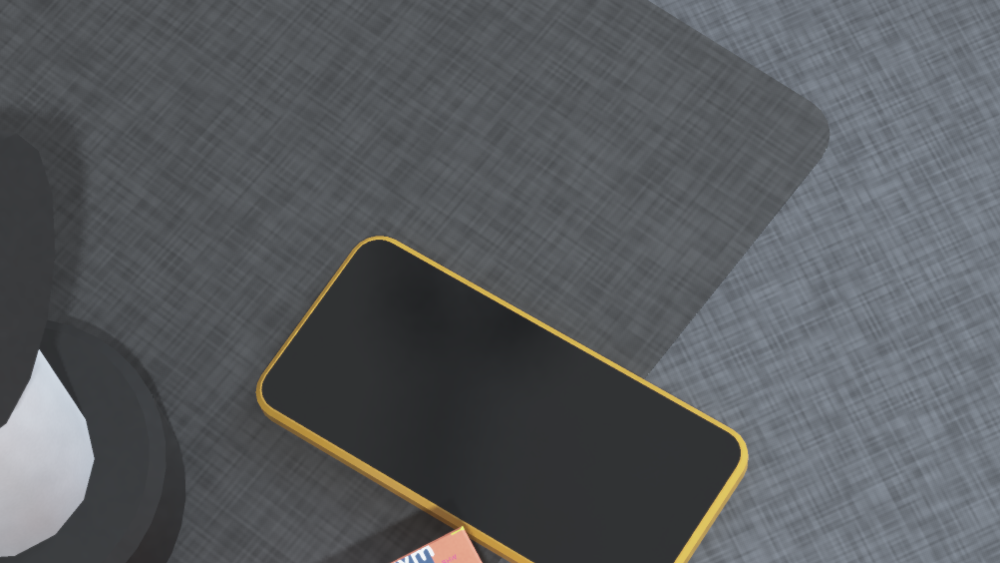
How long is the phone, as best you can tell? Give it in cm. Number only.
14.2
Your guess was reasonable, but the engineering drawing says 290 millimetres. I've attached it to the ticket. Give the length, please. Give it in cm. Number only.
29
